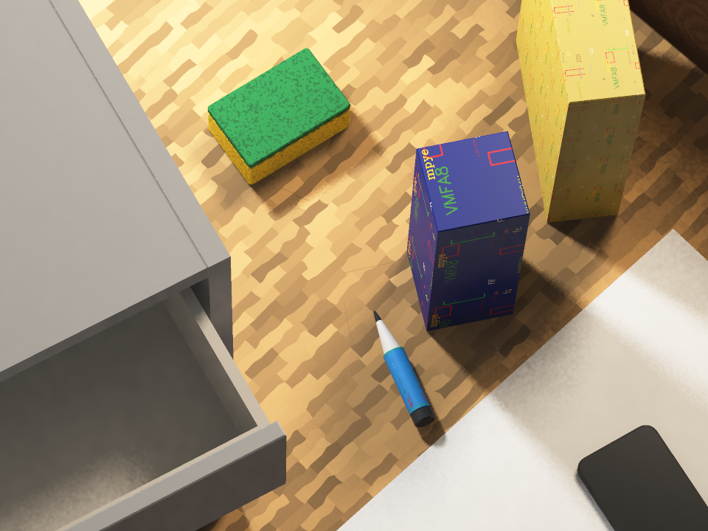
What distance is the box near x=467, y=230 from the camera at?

2.49 m.

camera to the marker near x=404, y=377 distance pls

Approximately 2.63 m.

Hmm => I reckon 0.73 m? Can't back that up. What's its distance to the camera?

Estimated at 2.63 m.

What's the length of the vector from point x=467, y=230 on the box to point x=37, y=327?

Looks like 0.45 m.

